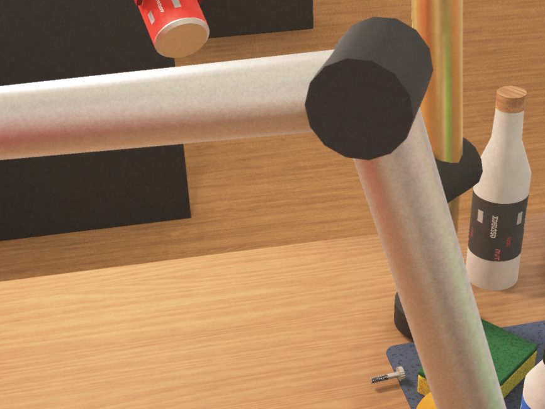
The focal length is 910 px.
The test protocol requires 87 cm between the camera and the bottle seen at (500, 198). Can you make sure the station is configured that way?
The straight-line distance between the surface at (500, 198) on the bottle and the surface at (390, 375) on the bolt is 23 cm.
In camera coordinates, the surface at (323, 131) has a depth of 46 cm.
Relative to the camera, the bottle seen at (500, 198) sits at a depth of 95 cm.
